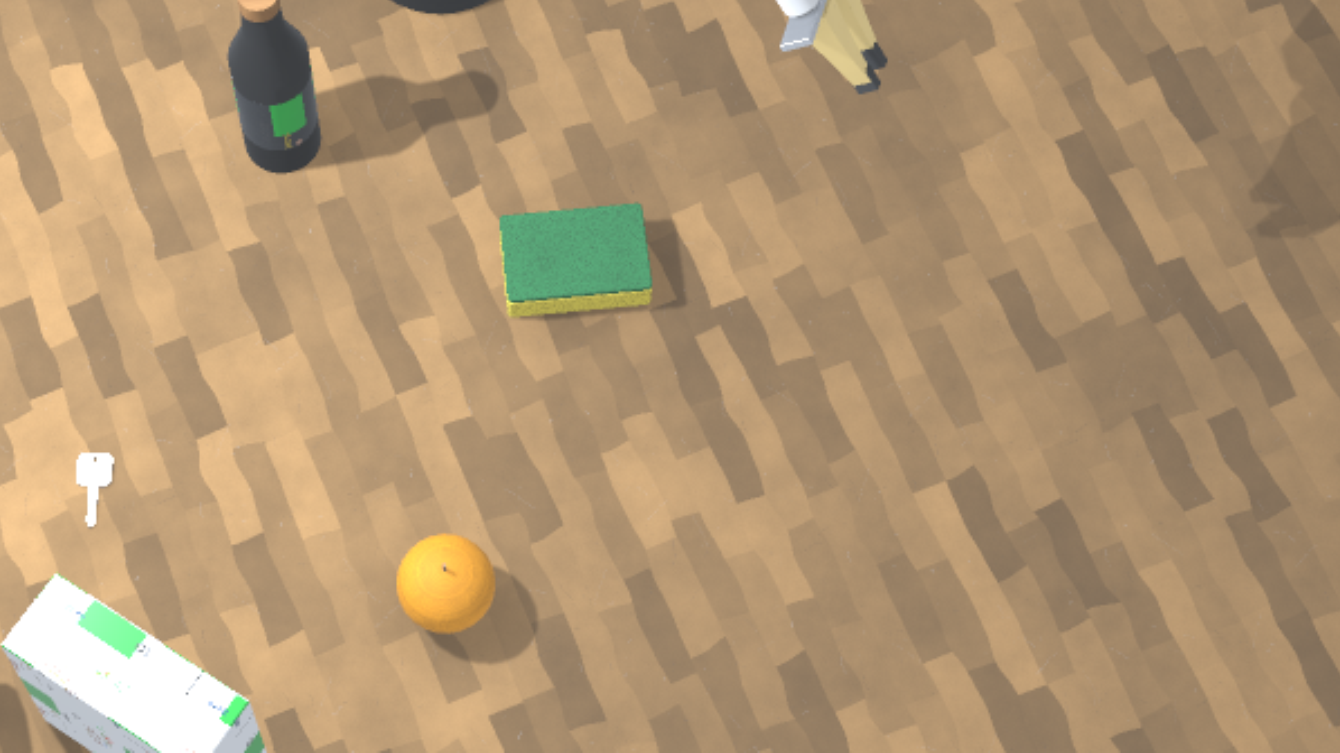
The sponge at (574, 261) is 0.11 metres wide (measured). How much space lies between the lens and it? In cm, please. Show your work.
Actual size ≈ 11.0 cm (from the question)
Edge pixels: (502, 266), (645, 253)
Apparent size = √((645 - 502)² + (266 - 253)²) = 144 px
Focal length ≈ 2780 px
Depth = focal length · actual size / apparent size = 2780 · 11.0 / 144 = 212.4 cm
